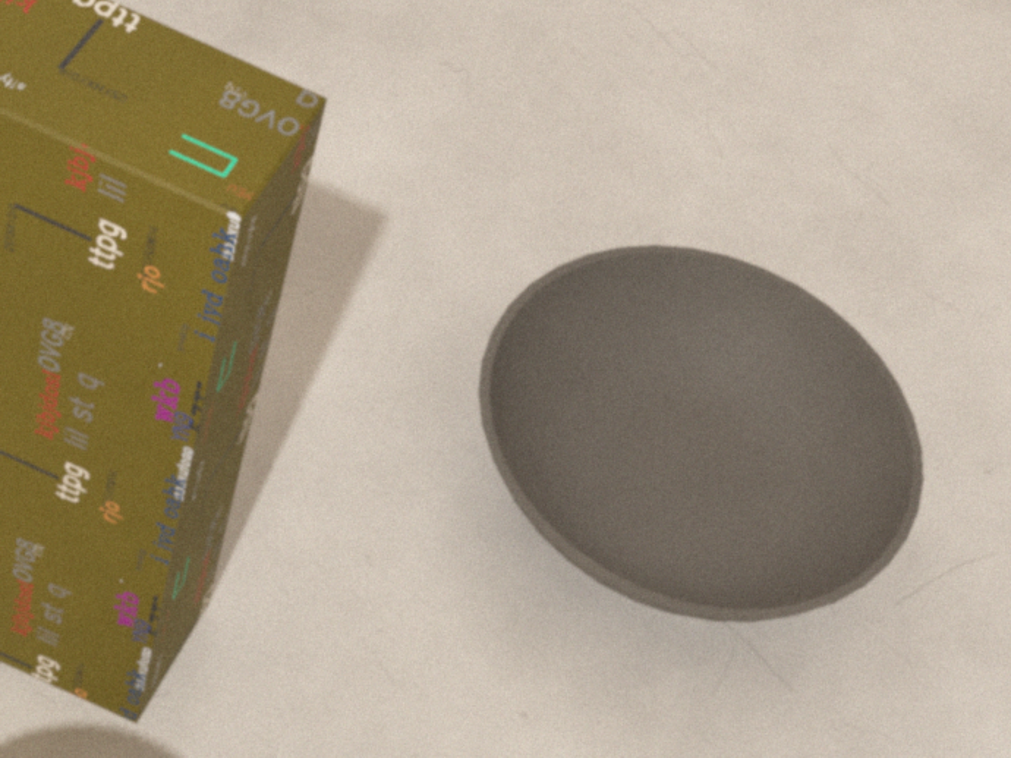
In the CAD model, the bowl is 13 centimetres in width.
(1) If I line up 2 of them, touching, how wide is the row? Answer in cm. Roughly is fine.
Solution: 26 centimetres.
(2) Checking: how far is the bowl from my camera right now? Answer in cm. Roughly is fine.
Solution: About 68 centimetres.
